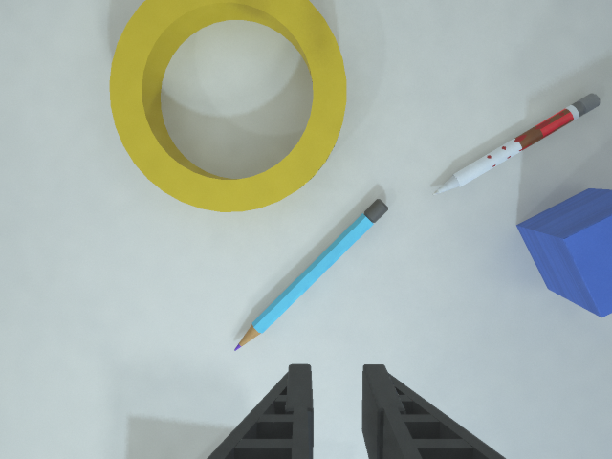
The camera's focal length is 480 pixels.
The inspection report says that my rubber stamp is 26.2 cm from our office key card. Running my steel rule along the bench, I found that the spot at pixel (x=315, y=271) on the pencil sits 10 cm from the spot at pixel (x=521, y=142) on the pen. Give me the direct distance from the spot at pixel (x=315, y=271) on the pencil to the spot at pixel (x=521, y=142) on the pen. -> 10 cm
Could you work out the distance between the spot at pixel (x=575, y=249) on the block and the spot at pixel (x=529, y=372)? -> 7.5 cm
